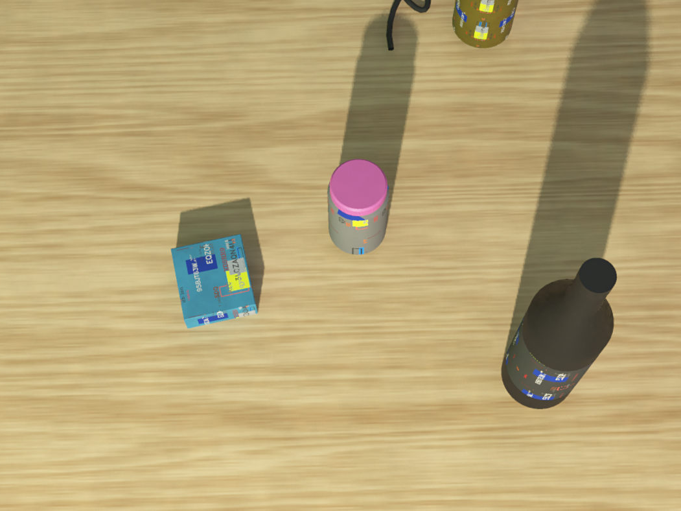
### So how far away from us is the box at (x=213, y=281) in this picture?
46.8 in.

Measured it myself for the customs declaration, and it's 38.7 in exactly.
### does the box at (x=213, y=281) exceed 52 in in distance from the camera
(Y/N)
N.

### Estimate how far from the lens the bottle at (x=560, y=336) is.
31.9 in.

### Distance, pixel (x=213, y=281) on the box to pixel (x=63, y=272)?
5.5 in.

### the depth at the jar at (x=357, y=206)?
36.5 in.

